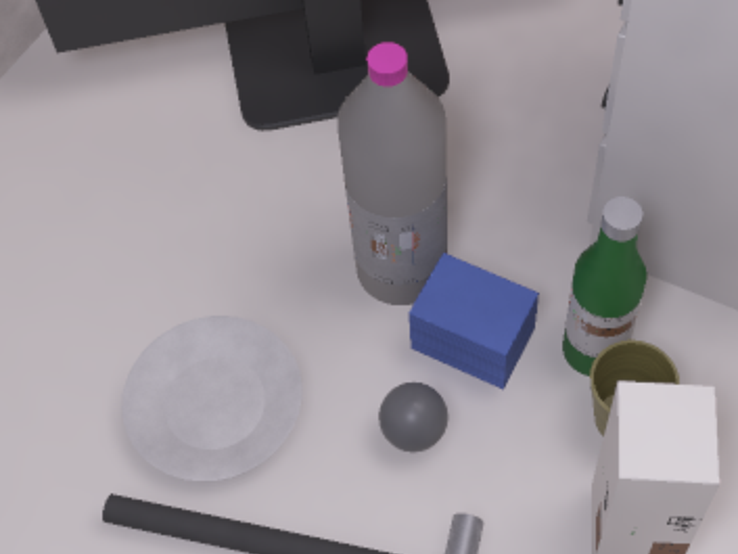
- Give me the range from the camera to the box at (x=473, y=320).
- 1123mm or so.
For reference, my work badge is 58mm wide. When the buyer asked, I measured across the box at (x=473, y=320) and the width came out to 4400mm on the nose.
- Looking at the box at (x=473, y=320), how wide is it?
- It looks closer to 103mm, so I'd double-check that 4400mm.
